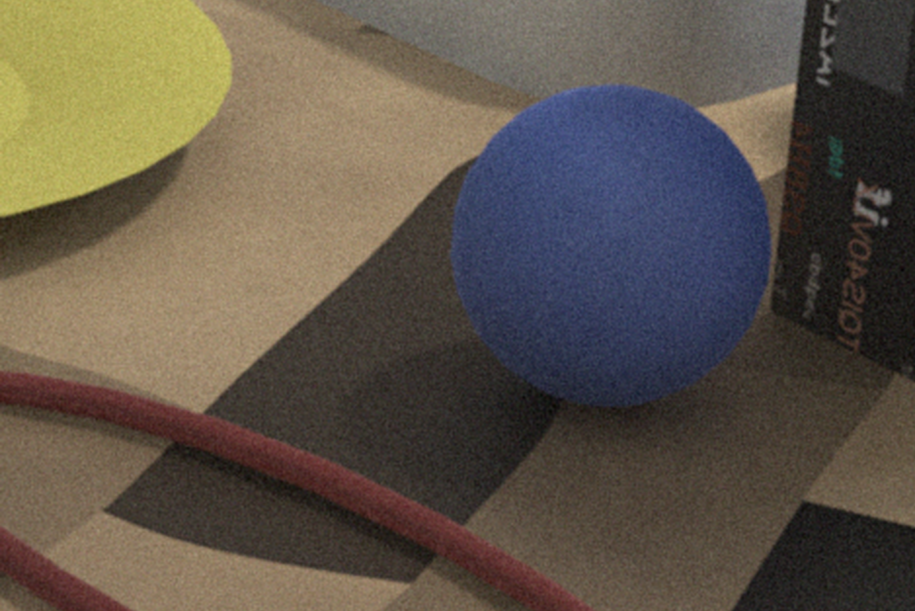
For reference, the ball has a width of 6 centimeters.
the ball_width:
6 centimeters
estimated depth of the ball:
65 centimeters
